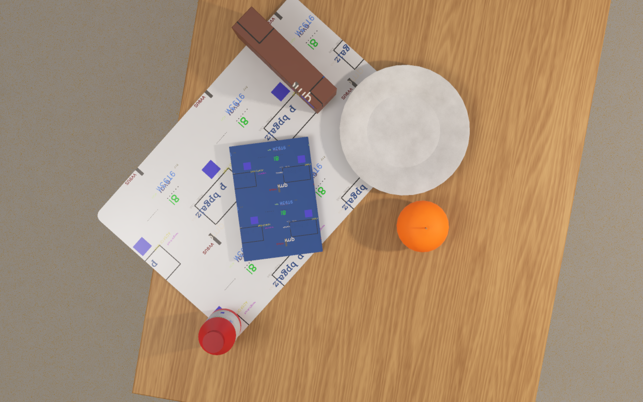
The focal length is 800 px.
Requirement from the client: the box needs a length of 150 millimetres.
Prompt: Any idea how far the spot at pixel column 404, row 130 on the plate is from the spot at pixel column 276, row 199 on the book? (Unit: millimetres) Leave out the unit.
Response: 225

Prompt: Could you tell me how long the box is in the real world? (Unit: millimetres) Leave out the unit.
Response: 173

